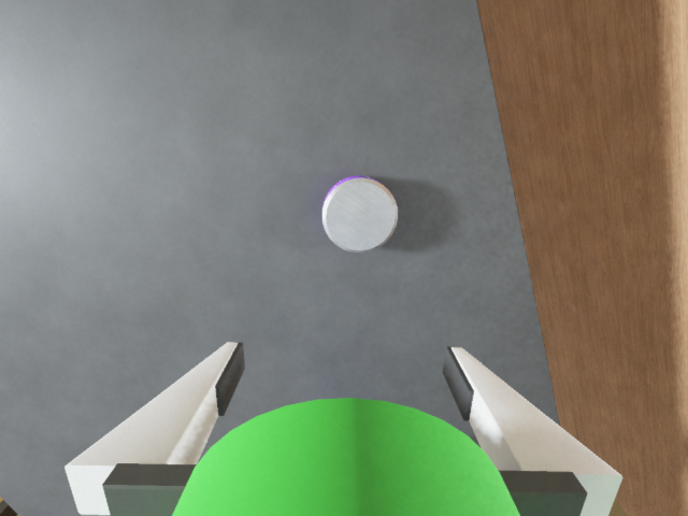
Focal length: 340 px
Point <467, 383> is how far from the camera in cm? 11 centimeters
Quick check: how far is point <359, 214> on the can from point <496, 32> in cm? 84.9 centimeters
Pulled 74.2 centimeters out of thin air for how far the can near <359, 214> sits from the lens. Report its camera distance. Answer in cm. 37.2 centimeters
